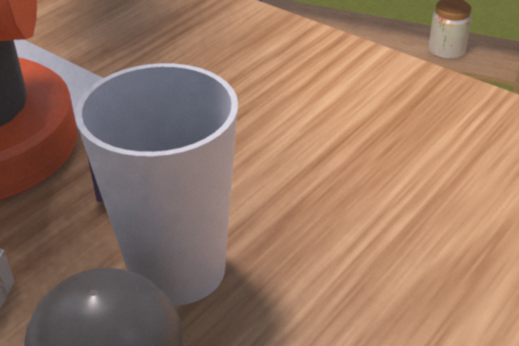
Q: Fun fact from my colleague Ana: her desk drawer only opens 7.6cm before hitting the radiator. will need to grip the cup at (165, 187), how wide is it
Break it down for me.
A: Distance from the camera ≈ 39.8 cm
Endpoints: (104, 204), (233, 160)
Size in pixels = √((233 - 104)² + (204 - 160)²) = 136 px
Focal length ≈ 810 px
True size = distance from the camera × size in pixels / focal length = 39.8 × 136 / 810 = 6.7 cm
